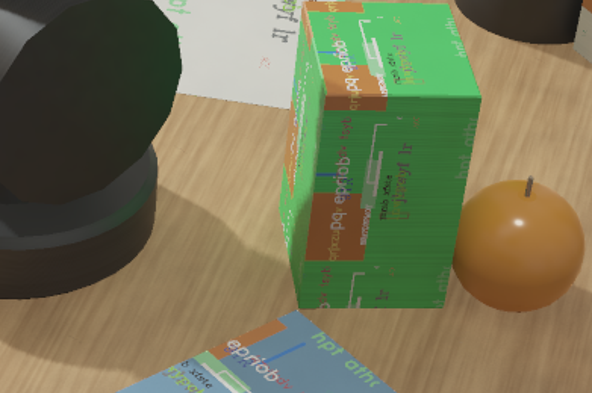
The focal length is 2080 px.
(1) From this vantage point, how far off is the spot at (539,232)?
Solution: It's roughly 0.914 meters from the lens.
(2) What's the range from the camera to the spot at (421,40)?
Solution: Looks like 0.91 meters.
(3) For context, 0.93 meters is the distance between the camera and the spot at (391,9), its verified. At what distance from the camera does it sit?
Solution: 0.93 meters from the camera.
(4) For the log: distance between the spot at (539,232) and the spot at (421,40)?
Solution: I get 0.099 meters.
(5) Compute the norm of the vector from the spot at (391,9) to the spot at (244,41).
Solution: I get 0.2 meters.
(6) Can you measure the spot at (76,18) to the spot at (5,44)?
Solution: It comes to 0.031 meters.
